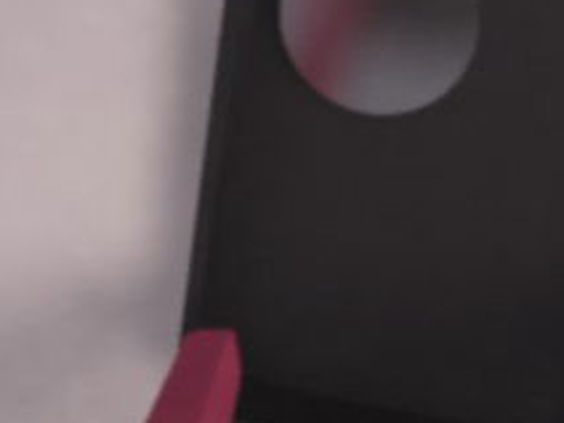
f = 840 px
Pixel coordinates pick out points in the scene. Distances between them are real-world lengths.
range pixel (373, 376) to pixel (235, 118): 47 millimetres
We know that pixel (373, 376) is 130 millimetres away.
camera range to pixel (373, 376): 130 millimetres
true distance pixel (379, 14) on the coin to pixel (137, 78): 34 millimetres
